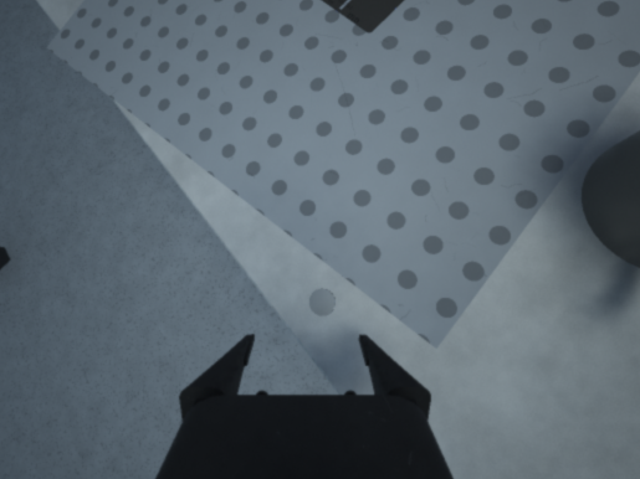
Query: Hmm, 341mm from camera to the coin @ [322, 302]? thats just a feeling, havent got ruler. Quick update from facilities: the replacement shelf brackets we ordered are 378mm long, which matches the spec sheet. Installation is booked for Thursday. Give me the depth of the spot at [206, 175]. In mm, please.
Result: Relative to the camera, the spot at [206, 175] sits at a depth of 243mm.
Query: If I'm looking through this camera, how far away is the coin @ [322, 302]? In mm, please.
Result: The coin @ [322, 302] has a depth from the camera of 205mm.
